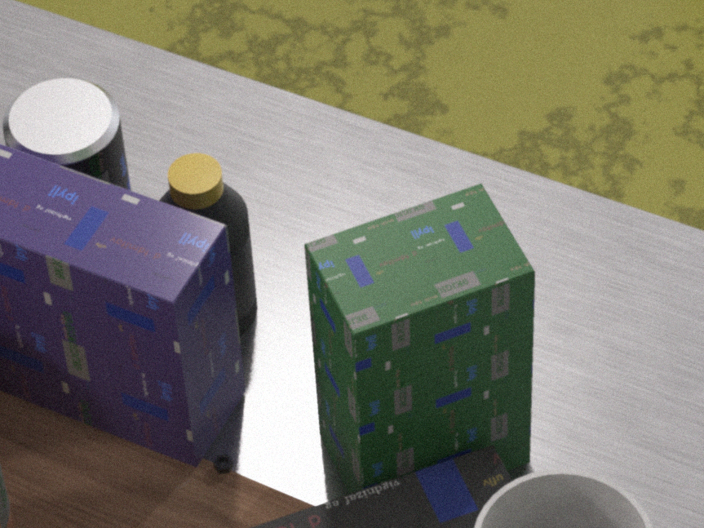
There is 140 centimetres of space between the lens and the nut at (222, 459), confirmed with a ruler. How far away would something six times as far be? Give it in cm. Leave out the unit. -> 840
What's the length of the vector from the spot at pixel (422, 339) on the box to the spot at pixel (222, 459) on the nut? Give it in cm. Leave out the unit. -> 18
